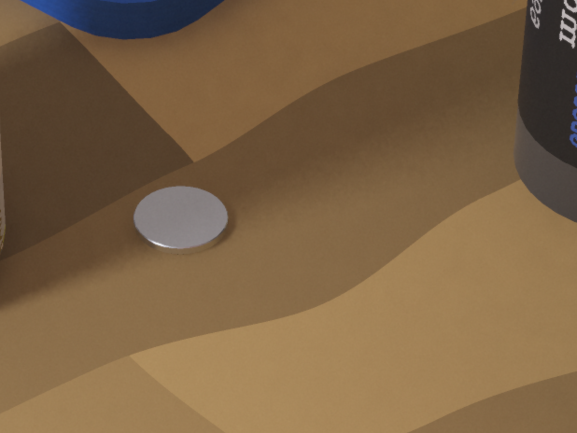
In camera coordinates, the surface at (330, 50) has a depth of 69 centimeters.
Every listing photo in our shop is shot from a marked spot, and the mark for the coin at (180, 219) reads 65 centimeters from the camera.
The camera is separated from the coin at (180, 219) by 65 centimeters.
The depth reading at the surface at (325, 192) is 66 centimeters.
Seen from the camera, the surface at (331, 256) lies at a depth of 65 centimeters.
